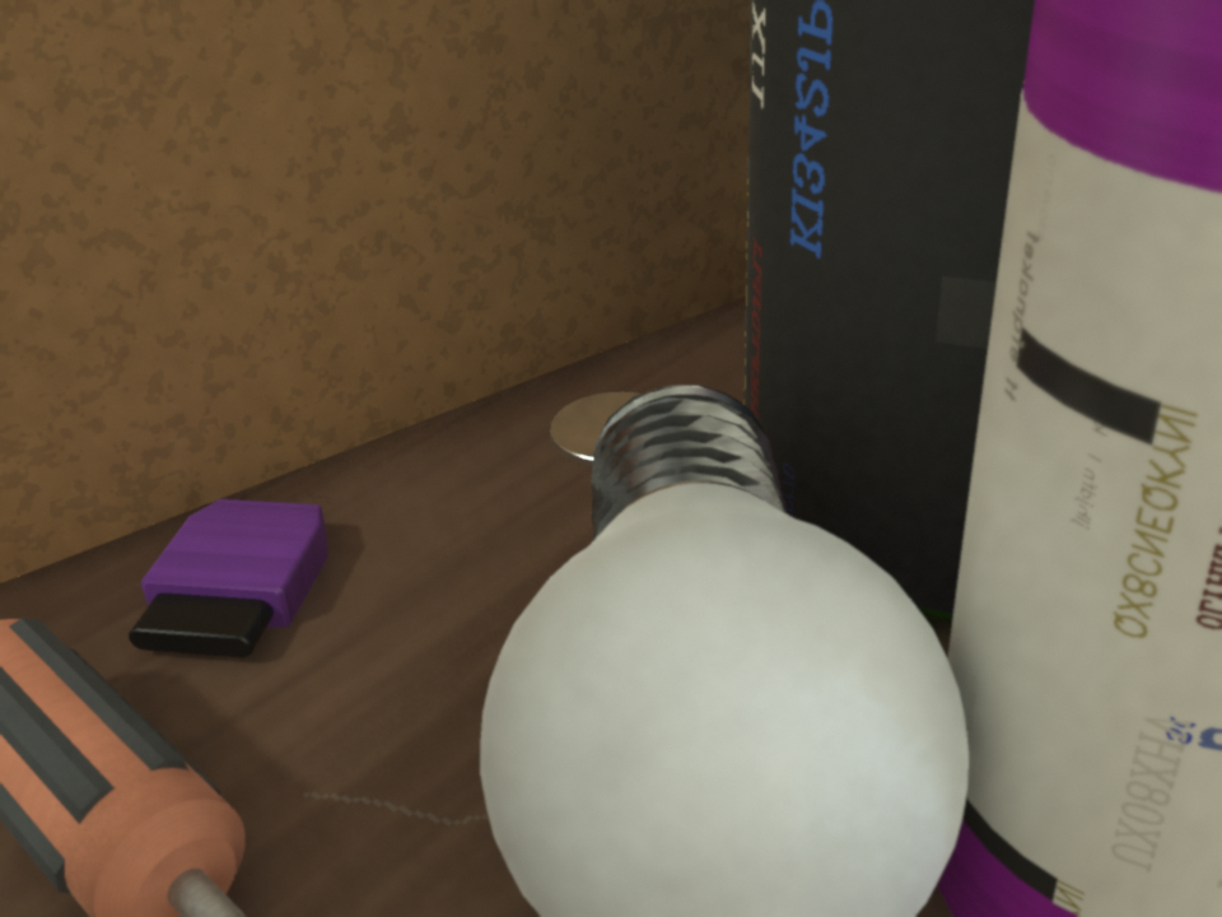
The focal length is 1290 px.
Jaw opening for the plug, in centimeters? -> approx. 2.4 centimeters
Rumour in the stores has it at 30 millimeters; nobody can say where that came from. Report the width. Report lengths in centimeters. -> approx. 2.4 centimeters
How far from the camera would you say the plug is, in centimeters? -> approx. 19.4 centimeters
